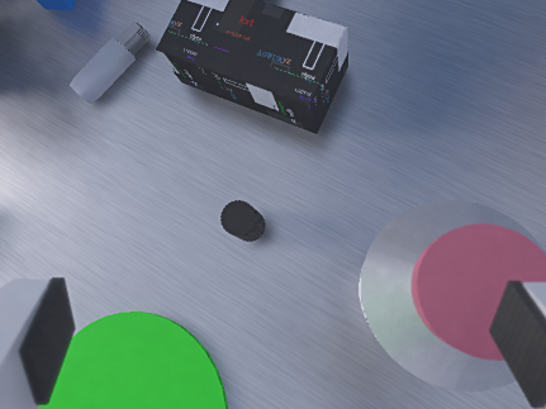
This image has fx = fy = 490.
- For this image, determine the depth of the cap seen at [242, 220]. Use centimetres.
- Around 22.1 centimetres.
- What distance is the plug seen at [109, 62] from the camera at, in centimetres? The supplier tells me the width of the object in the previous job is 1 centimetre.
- That's 26.3 centimetres.
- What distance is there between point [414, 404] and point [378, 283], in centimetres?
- I'd say 10.2 centimetres.
